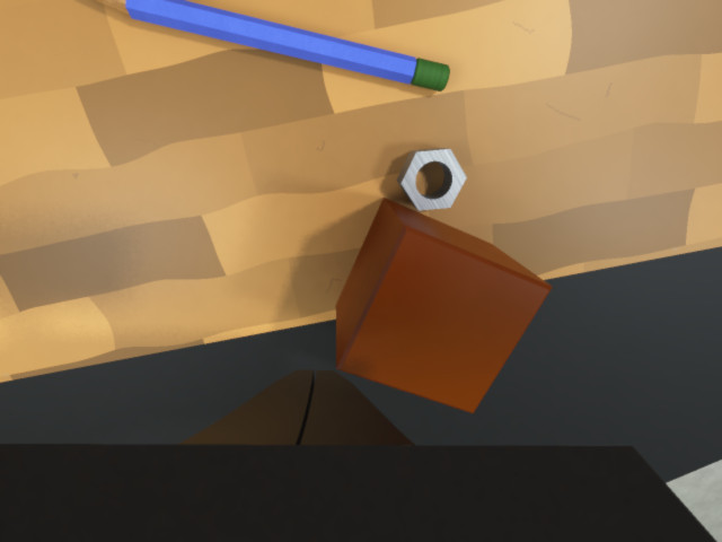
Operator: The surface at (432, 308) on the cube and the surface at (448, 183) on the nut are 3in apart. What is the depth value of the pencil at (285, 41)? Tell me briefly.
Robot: It's 6.8in away.
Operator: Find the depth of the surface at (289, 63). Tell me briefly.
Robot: Depth: 7.3in.
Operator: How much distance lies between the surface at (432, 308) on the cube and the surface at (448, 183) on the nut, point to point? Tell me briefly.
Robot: It's 3in, as stated.
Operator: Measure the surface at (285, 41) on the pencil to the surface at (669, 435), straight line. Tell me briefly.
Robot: 14.3in
